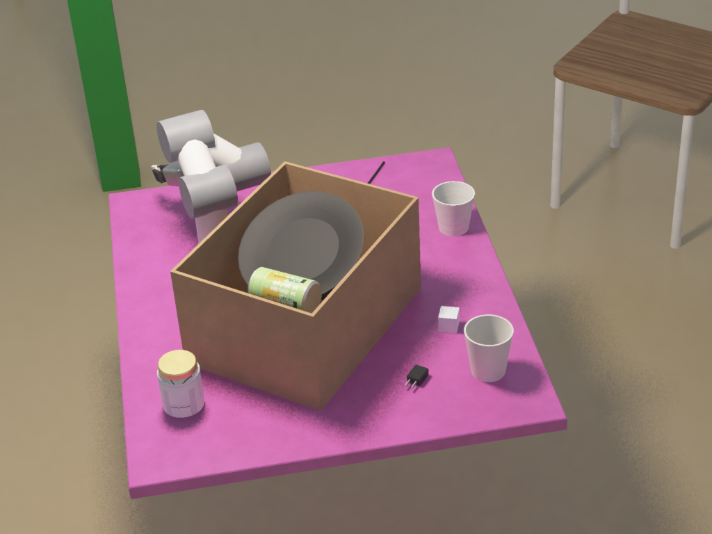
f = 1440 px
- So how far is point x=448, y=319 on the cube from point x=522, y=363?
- The distance is about 0.17 m.
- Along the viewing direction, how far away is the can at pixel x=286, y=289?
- Roughly 2.59 m.
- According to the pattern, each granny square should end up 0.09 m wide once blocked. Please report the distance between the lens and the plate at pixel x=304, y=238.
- It's roughly 2.74 m from the lens.
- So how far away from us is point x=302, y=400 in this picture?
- About 2.63 m from the camera.
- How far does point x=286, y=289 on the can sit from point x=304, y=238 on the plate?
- That's roughly 0.18 m.
